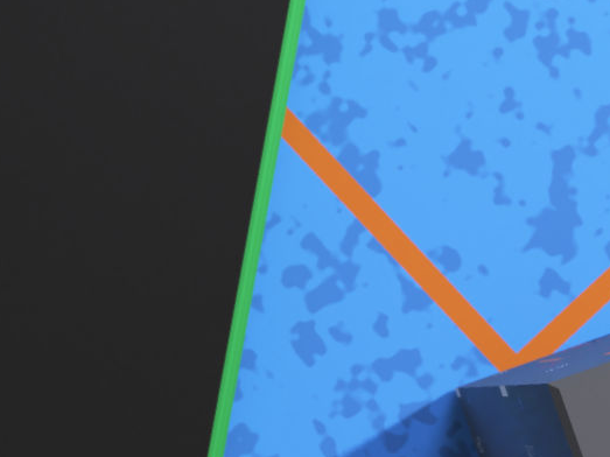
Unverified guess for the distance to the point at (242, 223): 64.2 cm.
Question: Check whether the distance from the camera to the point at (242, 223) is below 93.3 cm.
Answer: yes

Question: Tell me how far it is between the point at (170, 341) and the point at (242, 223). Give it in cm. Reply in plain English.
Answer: roughly 1.8 cm

